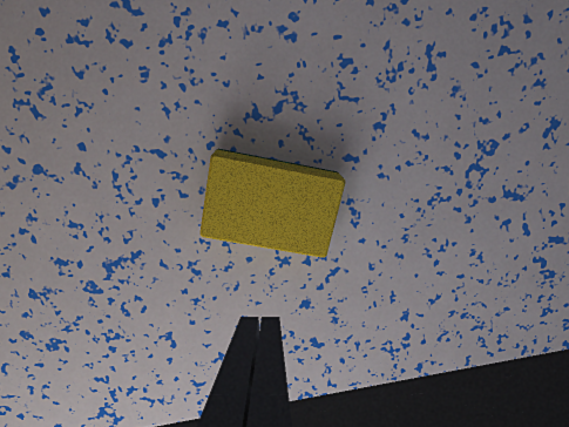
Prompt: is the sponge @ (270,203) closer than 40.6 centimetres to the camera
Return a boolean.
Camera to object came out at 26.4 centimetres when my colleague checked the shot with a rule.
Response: true

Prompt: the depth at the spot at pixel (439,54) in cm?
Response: 26.5 centimetres

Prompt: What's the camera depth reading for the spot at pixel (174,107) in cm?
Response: 26.8 centimetres

